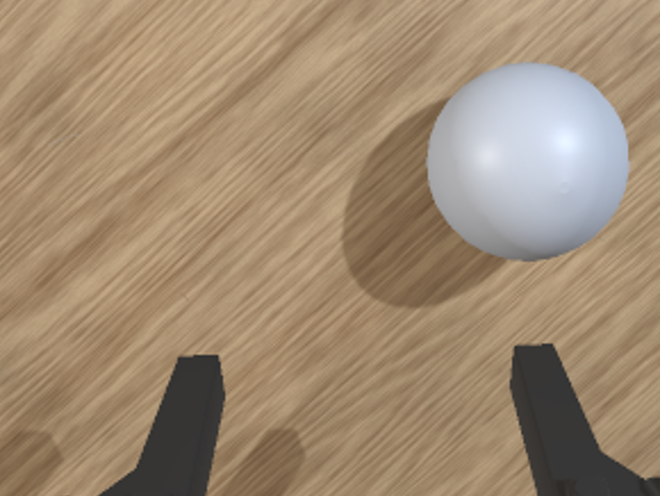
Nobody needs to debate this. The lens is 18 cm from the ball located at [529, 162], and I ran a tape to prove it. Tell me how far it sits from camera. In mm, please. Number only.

180

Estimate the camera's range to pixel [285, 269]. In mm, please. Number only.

240

